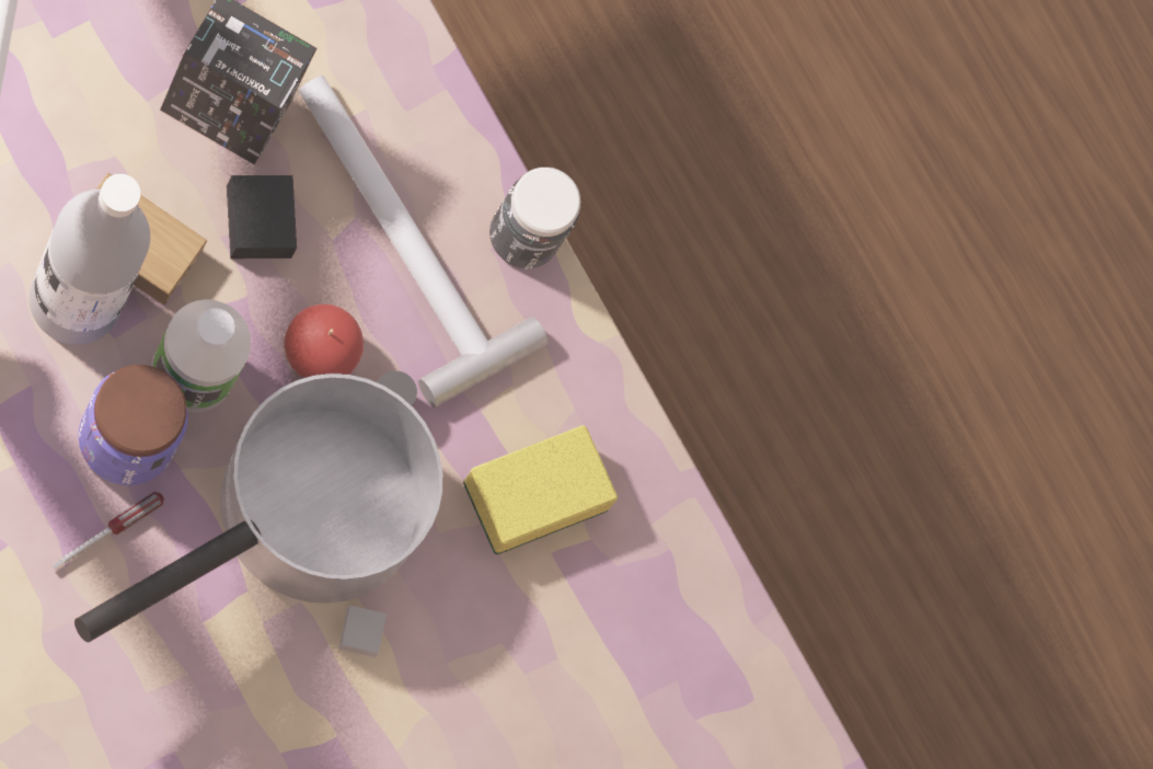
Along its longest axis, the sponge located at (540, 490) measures 0.11 metres.
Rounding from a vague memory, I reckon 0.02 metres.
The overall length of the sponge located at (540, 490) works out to 0.11 metres.
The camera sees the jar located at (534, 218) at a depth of 5.14 metres.
